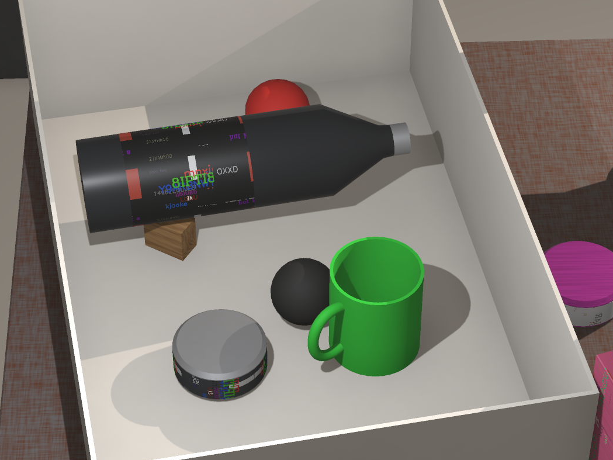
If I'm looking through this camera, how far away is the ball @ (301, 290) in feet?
About 5.9 ft from the camera.
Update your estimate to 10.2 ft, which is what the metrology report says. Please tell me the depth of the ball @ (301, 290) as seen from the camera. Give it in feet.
The camera is 10.2 ft from the ball @ (301, 290).
